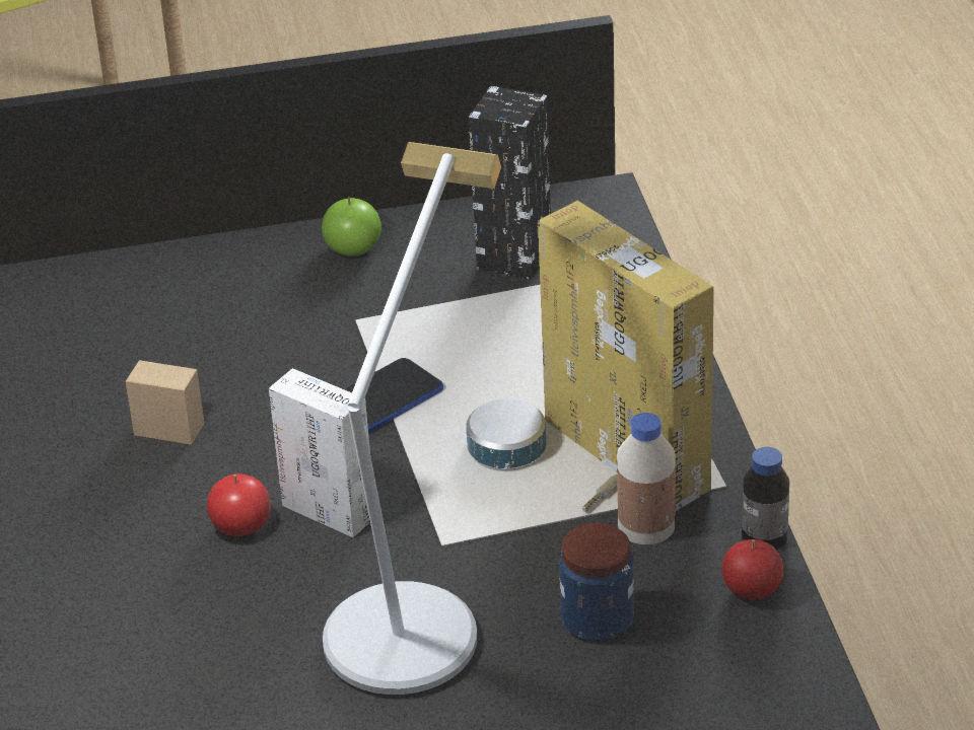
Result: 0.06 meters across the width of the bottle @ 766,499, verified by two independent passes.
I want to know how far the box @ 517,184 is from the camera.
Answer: Depth: 3.86 meters.
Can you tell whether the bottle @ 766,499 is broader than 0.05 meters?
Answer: Yes
